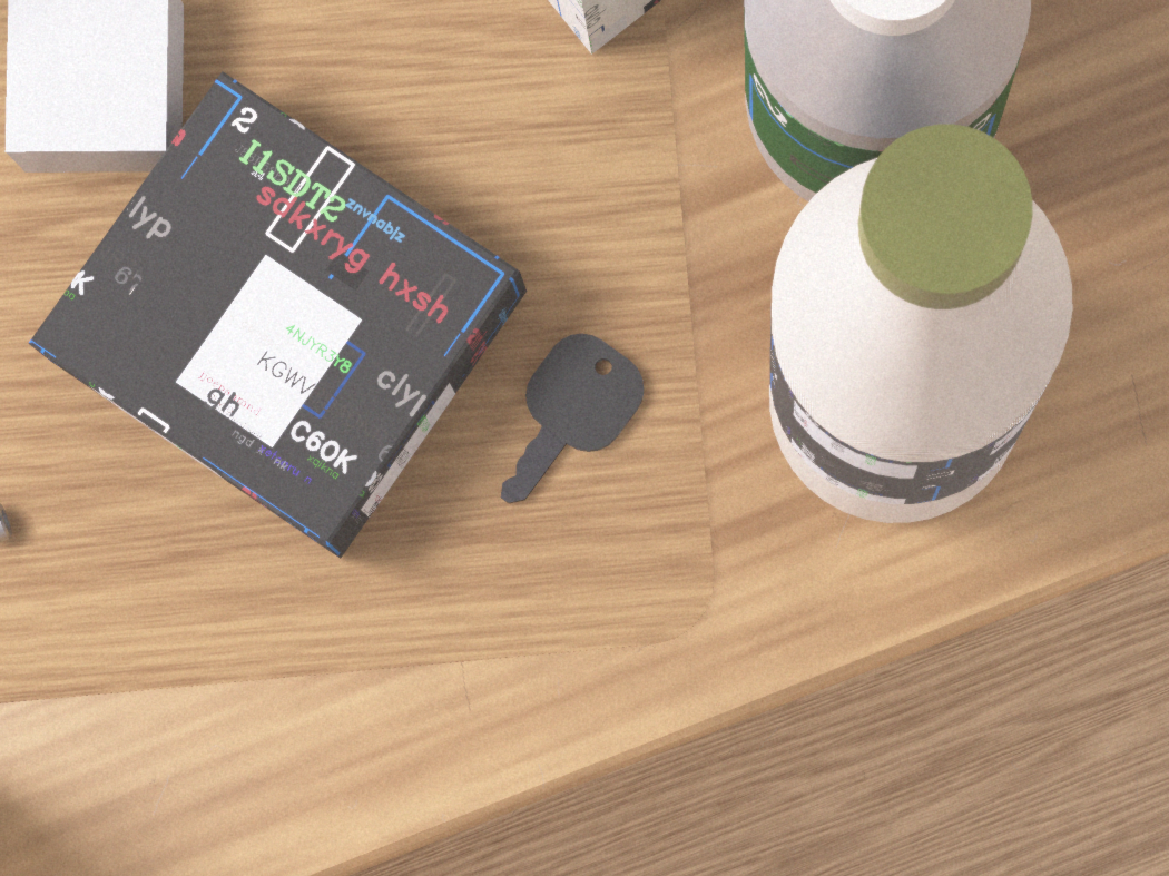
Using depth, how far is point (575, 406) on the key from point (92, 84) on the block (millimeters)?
Roughly 135mm
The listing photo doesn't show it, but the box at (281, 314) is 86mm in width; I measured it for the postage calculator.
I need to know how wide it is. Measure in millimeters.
86mm
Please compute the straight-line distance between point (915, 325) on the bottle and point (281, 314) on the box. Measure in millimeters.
Roughly 216mm
